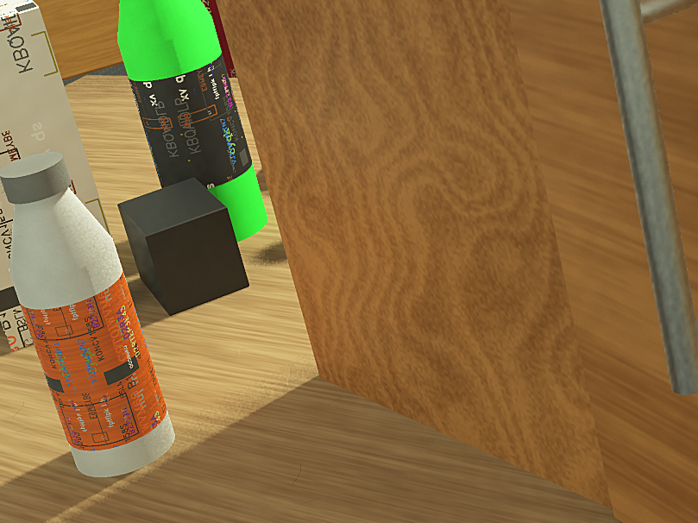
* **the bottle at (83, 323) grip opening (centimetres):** 4.9
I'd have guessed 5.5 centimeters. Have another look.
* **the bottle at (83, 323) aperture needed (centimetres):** 4.9
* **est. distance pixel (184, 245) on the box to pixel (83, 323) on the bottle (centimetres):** 18.8
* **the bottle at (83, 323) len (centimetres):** 15.8
